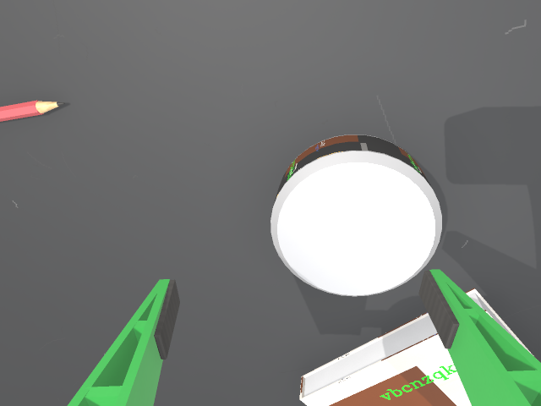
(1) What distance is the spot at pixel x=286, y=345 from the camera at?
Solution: ~277 mm
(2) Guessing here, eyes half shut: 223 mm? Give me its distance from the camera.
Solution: ~277 mm
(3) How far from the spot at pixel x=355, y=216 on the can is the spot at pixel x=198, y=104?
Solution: ~104 mm
